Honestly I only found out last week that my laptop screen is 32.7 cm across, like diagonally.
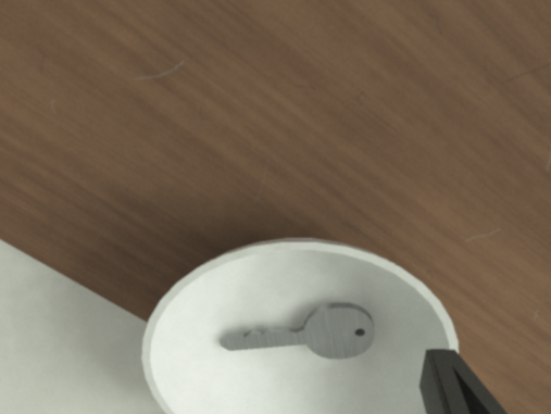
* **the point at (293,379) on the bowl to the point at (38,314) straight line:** 11 cm.
